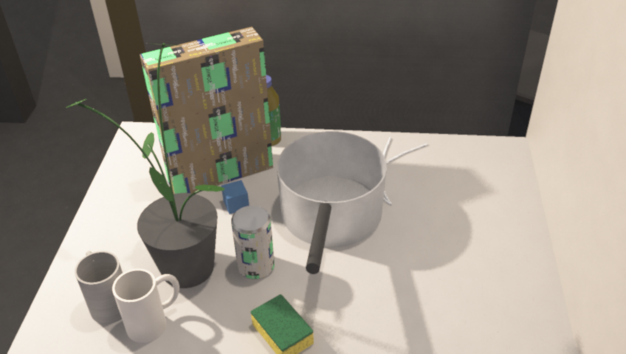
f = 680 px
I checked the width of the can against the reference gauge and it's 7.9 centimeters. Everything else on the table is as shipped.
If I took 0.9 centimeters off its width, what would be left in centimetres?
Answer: 7 centimeters
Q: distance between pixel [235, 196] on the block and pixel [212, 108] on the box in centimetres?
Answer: 21.1 centimeters
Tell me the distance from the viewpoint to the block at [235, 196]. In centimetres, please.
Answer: 159.2 centimeters
